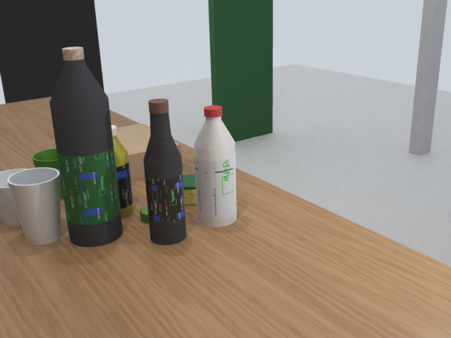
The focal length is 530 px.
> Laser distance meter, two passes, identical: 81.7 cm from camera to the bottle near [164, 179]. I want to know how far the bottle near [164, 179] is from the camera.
81.7 cm
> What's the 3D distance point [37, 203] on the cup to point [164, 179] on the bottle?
20.6 cm
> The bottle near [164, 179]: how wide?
5.9 cm
